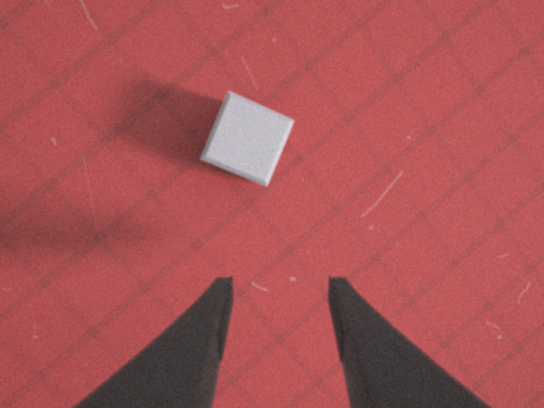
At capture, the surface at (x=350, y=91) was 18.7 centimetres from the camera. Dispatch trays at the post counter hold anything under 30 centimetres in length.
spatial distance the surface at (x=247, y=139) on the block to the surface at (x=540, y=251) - 16.1 centimetres.
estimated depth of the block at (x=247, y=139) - 15.5 centimetres.
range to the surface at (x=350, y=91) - 18.7 centimetres.
